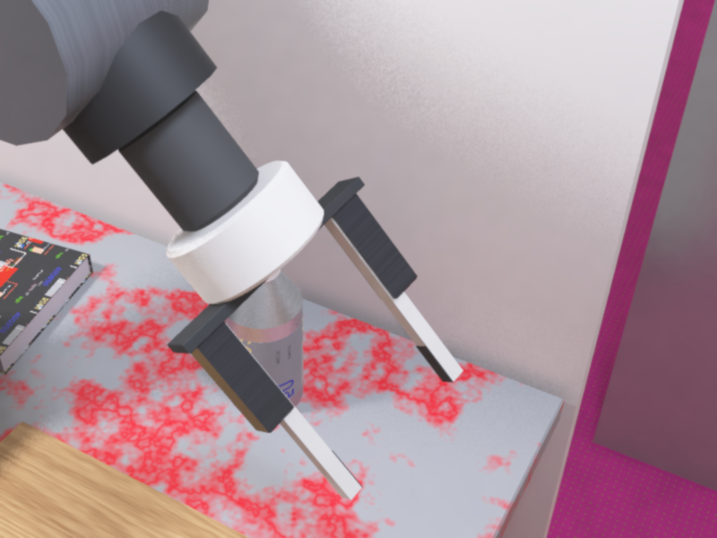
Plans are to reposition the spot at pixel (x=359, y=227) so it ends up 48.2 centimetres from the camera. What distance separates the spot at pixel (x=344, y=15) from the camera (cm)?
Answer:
78.5
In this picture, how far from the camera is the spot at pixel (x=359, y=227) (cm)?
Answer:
54.9
